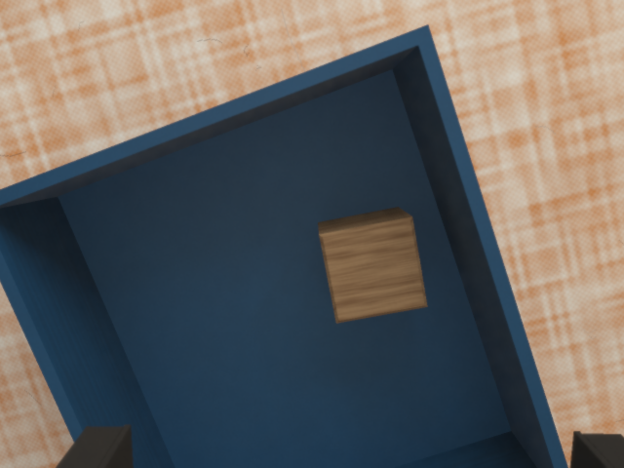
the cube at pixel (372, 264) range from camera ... 186 millimetres
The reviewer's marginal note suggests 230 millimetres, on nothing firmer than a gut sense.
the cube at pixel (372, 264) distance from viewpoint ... 186 millimetres
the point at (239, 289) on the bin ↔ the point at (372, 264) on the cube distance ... 62 millimetres
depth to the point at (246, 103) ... 159 millimetres
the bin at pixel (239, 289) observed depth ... 220 millimetres
